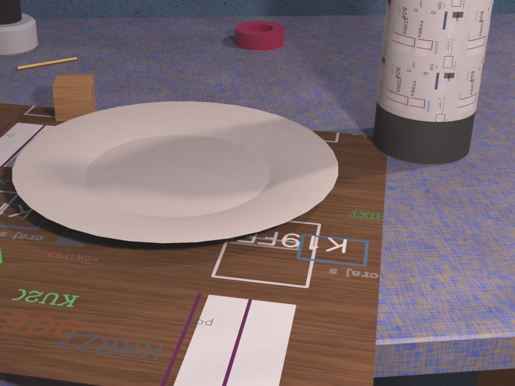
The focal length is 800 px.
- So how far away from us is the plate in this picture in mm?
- 668 mm
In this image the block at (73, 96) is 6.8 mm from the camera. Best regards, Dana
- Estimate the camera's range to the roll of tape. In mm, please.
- 971 mm
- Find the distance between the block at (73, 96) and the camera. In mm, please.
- About 758 mm, going by the photo. Is 6.8 mm a typo?
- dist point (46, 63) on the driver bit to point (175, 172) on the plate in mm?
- 322 mm
